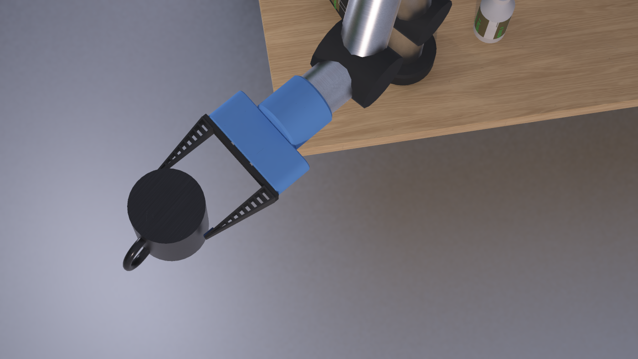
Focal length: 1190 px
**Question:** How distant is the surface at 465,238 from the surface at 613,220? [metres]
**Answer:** 0.3 m

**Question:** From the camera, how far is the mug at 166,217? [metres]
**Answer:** 1.4 m

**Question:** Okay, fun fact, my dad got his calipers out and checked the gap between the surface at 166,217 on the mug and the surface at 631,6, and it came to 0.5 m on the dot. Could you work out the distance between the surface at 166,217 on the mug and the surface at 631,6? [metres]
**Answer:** 0.5 m

